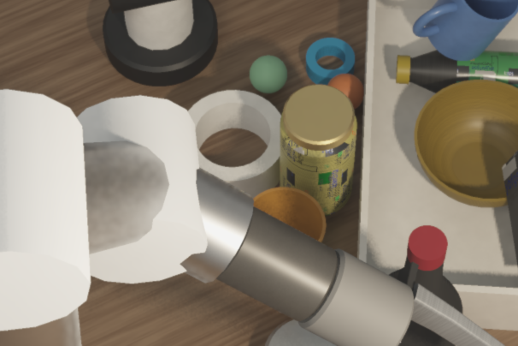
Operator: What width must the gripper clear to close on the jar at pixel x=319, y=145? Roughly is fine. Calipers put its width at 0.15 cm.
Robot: About 7 cm, going by the photo. Is 0.15 cm a typo?
